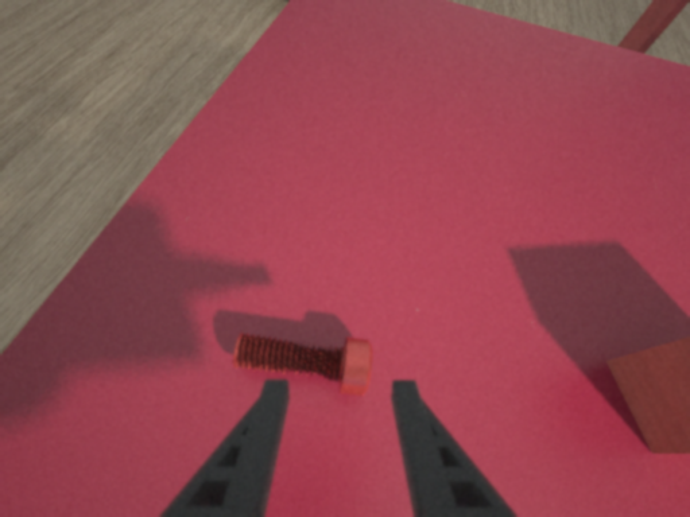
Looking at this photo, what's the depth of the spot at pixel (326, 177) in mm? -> 224
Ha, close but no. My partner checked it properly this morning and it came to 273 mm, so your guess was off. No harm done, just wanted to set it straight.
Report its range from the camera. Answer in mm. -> 273
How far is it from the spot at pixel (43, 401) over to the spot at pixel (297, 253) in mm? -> 157
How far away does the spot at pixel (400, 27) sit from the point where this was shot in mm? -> 406
